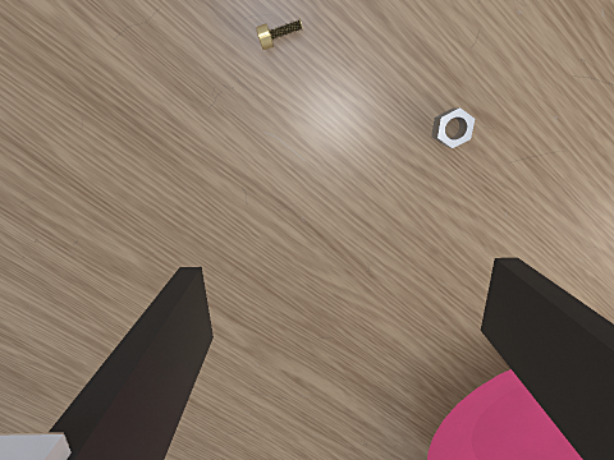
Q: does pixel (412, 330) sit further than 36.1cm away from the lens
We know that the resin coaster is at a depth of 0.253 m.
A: no
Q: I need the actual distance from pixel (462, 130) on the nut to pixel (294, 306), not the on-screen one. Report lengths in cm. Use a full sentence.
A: In the real scene, pixel (462, 130) on the nut and pixel (294, 306) are separated by 16cm, point to point.
